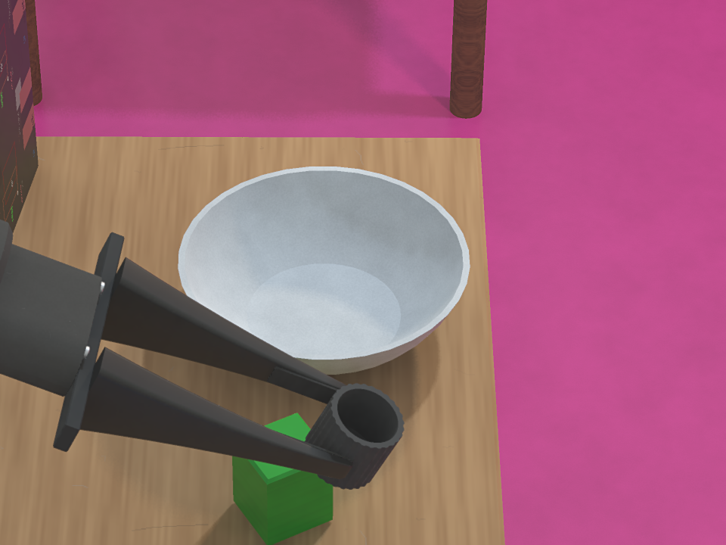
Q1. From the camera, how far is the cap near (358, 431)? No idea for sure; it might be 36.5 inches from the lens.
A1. 44.8 inches.

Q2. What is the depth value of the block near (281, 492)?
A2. 47.3 inches.

